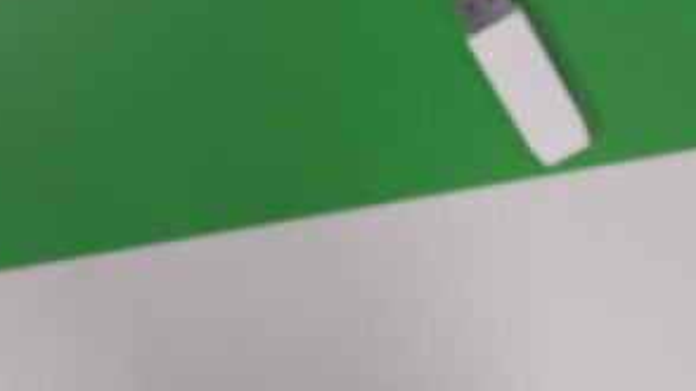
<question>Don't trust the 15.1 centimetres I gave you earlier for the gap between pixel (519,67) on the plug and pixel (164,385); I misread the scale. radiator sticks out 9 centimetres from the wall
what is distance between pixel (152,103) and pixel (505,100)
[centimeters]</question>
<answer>Roughly 9 centimetres</answer>
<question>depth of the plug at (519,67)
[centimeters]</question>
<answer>Roughly 22.9 centimetres</answer>
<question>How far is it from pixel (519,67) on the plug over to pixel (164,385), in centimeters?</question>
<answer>Roughly 14.4 centimetres</answer>
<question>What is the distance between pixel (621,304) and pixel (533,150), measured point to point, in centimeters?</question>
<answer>Roughly 6 centimetres</answer>
